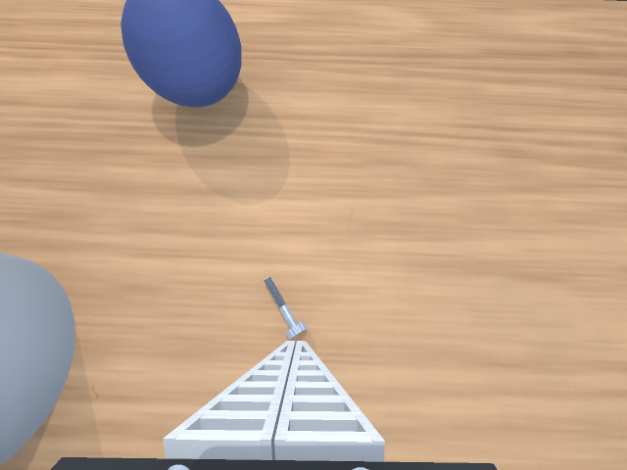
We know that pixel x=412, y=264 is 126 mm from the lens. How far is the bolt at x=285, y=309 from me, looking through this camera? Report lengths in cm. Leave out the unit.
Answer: 11.4
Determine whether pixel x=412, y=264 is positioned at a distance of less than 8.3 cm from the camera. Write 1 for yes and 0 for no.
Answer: 0
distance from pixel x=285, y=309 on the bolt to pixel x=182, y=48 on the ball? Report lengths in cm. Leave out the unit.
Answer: 10.9
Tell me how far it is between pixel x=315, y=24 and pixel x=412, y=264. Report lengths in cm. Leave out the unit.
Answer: 15
